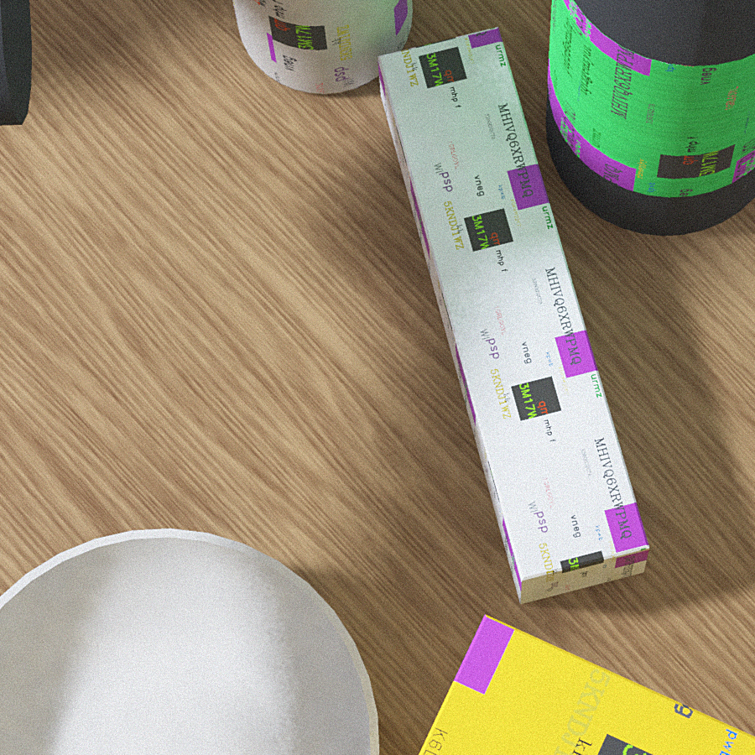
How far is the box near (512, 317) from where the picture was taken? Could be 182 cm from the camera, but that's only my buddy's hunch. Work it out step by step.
True size ≈ 4.8 cm
Endpoints: (445, 332), (575, 296)
Size in the image = sqrt((575 - 445)^2 + (332 - 296)^2) = 135 px
Focal length ≈ 2780 px
Depth = focal length * true size / size in the image = 2780 * 4.8 / 135 = 98.8 cm
